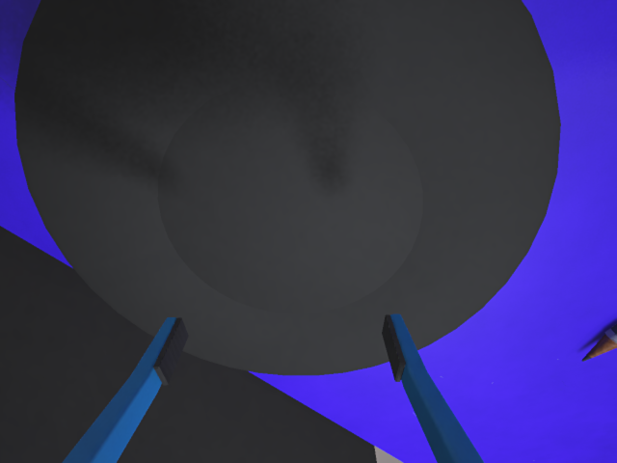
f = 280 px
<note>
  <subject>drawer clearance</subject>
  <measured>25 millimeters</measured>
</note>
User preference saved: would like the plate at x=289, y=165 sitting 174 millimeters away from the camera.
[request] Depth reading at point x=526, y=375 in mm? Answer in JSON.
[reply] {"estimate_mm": 251}
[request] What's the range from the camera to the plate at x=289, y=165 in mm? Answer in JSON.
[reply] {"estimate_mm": 146}
